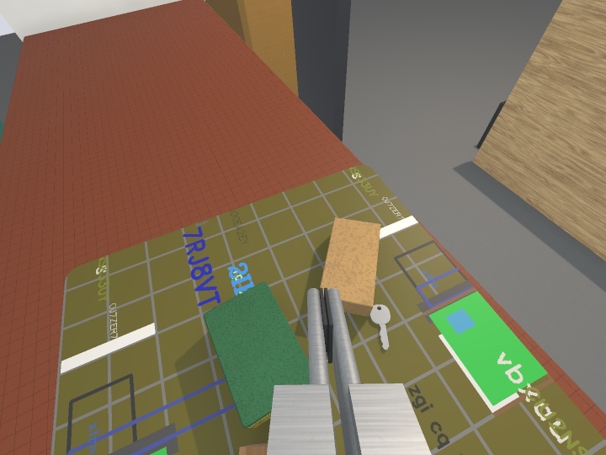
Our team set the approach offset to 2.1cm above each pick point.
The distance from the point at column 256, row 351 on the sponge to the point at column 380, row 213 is 21.5cm.
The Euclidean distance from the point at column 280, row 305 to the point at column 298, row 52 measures 126.6cm.
